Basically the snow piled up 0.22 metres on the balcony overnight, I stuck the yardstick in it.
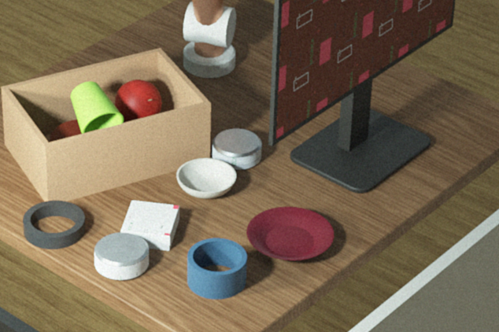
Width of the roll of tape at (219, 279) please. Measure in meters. 0.09 metres.
